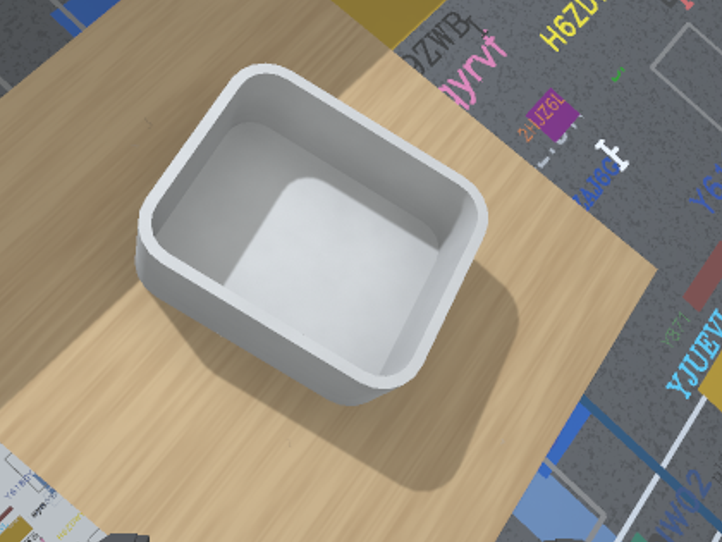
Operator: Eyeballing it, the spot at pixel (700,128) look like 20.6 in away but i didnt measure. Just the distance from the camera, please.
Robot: 23.7 in
